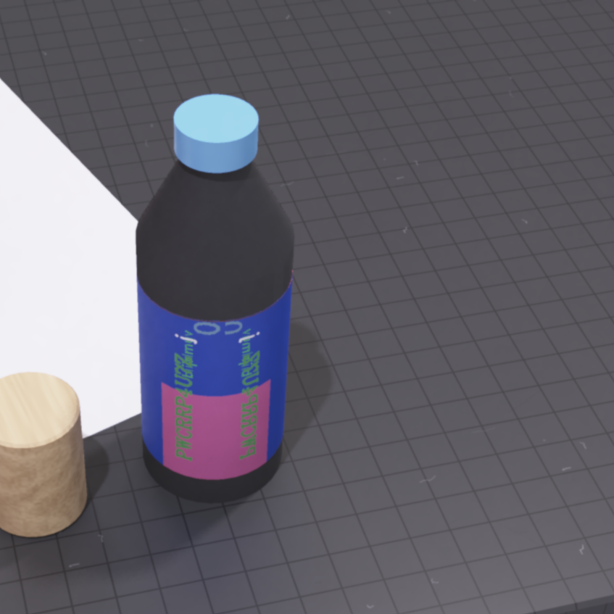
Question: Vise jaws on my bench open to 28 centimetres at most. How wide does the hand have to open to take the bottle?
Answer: approx. 6 centimetres

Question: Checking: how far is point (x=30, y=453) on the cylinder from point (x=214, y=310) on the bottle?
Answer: approx. 9 centimetres

